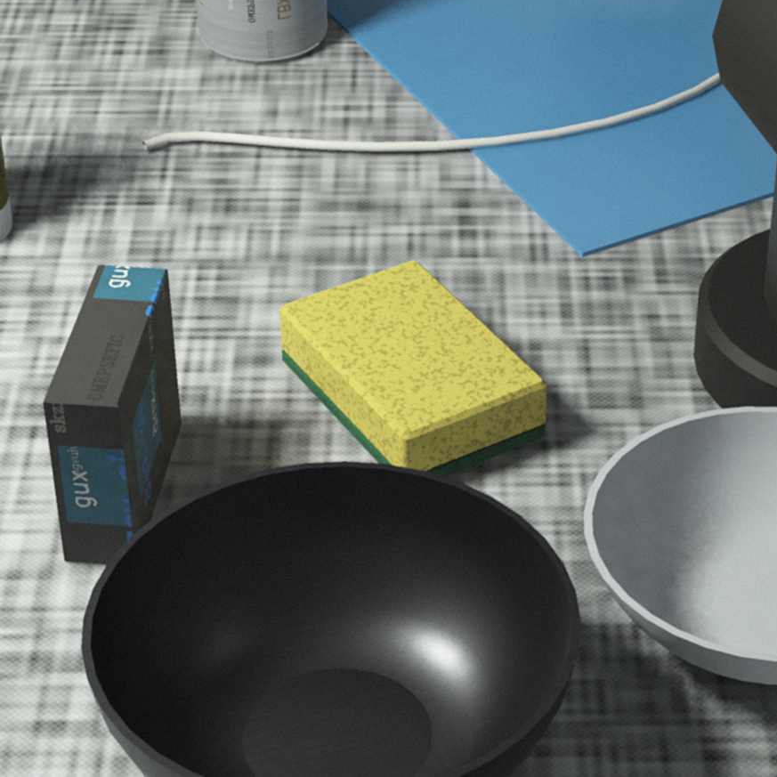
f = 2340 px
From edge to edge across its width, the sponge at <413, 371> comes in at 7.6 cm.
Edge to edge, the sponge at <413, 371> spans 7.6 cm.
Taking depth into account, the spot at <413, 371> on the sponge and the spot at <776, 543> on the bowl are 17 cm apart.
